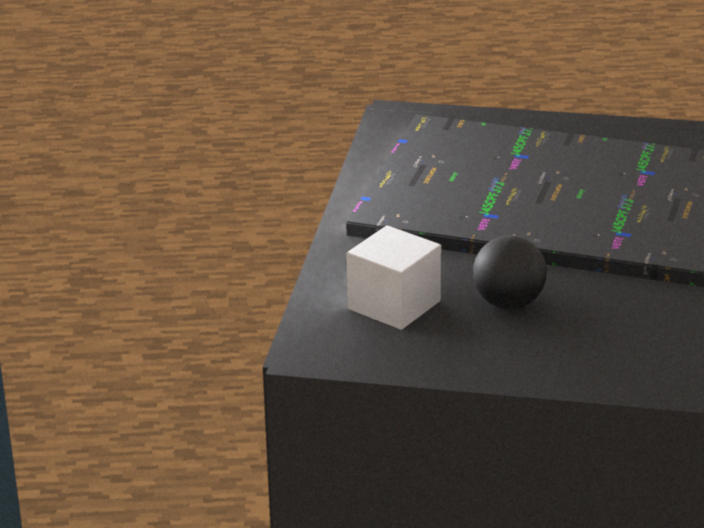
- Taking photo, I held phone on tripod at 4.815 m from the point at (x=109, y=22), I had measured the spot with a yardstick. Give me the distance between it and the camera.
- 4.815 m
